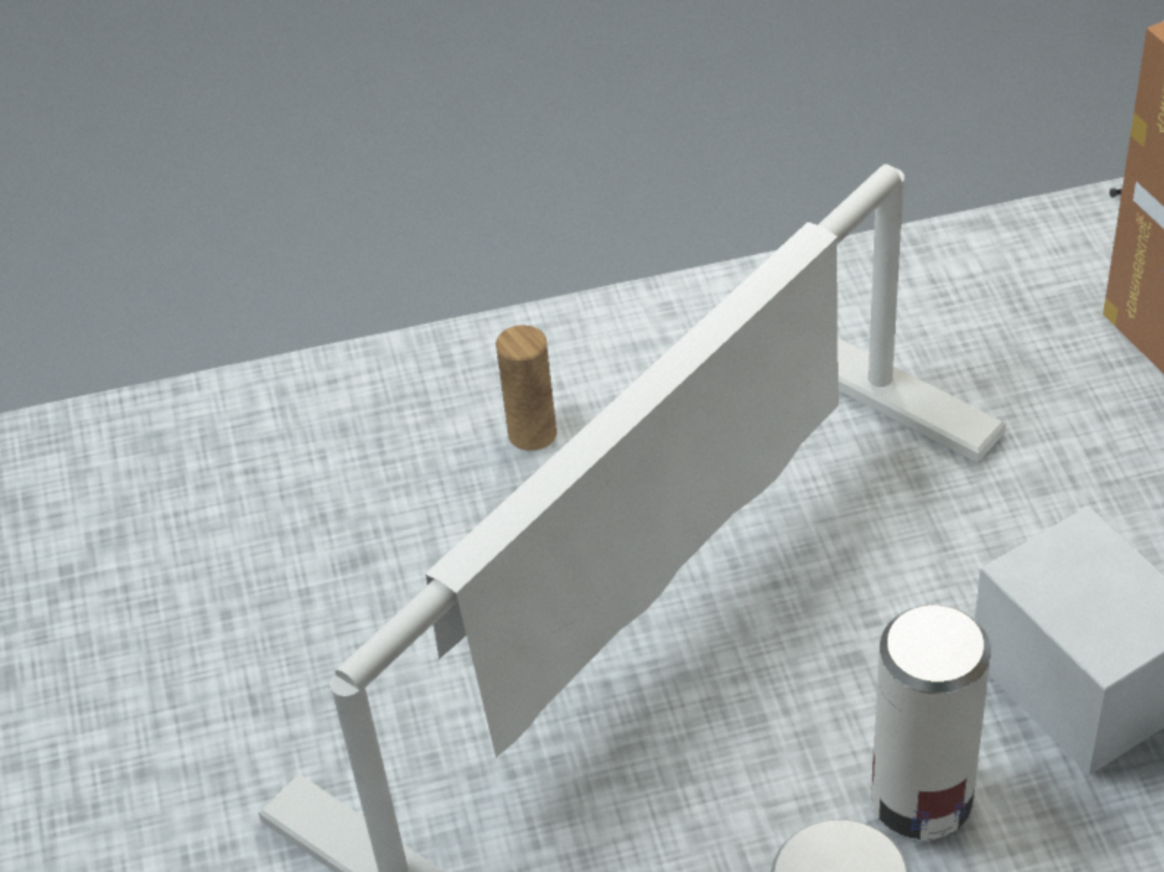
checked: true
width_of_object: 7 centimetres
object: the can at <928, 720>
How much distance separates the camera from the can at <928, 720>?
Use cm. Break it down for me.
Real size: about 7.0 cm (as stated)
Opposite edges: (875, 716), (981, 728)
Apparent size = sqrt((981 - 875)^2 + (728 - 716)^2) = 107 px
Focal length: about 2230 px
Depth = focal length * real size / apparent size = 2230 * 7.0 / 107 = 145.9 cm
